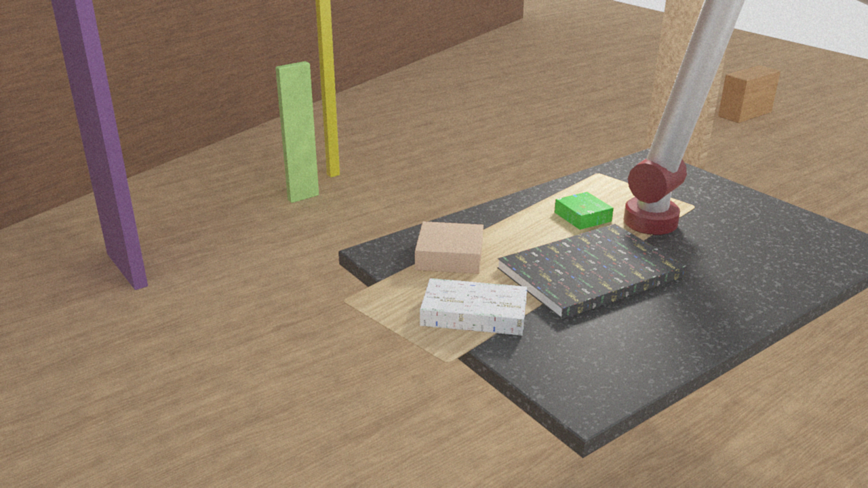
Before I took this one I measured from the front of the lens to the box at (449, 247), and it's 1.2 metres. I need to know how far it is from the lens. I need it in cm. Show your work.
Depth ≈ 120.0 cm (given)
There's nothing to calculate: the depth is 120.0 cm.
